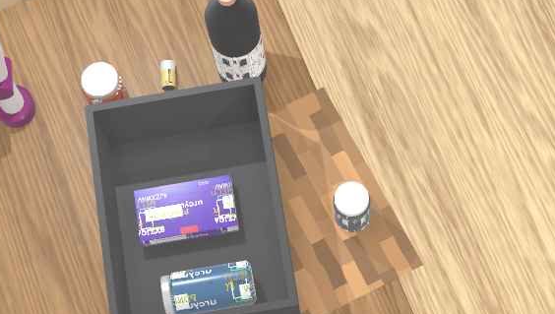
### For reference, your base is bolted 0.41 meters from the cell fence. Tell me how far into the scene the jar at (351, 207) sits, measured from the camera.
2.4 meters

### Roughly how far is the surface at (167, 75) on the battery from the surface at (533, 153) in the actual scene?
1.21 meters

